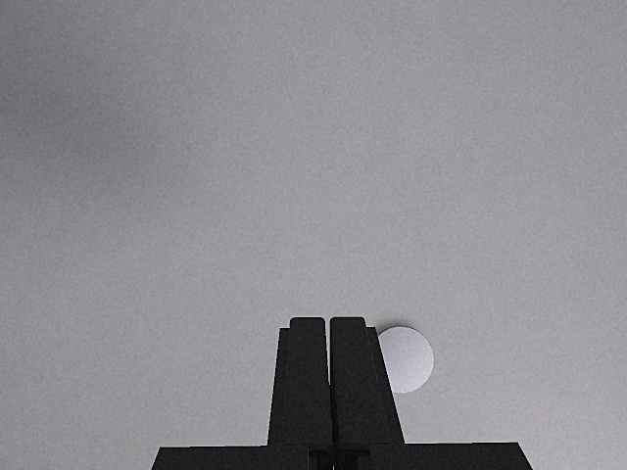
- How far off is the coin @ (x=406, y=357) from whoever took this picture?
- I'd say 154 mm.
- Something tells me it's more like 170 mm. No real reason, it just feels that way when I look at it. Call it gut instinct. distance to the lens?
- About 154 mm.
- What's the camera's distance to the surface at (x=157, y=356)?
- 152 mm or so.
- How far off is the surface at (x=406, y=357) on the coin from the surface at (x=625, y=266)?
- Around 83 mm.
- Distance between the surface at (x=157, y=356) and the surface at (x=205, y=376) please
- Just about 17 mm.
